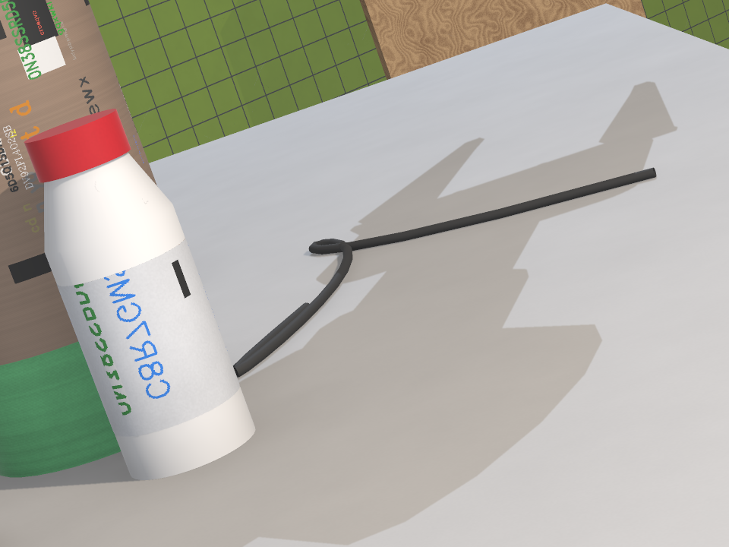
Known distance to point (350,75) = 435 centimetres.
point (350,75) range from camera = 435 centimetres
